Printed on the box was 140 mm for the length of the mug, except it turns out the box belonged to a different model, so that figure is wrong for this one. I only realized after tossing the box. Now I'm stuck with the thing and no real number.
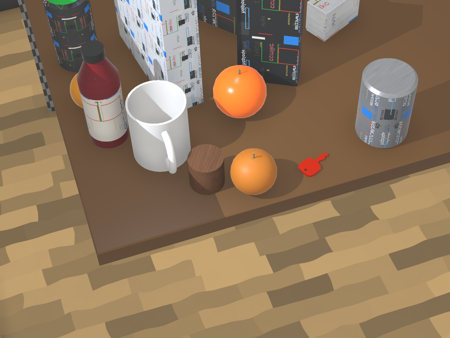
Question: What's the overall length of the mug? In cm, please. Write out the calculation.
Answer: Distance ≈ 116.7 cm
Edge pixels: (153, 80), (162, 171)
Apparent span = sqrt((162 - 153)^2 + (171 - 80)^2) = 91 px
Focal length ≈ 850 px
True span = distance * apparent span / focal length = 116.7 * 91 / 850 = 12.5 cm
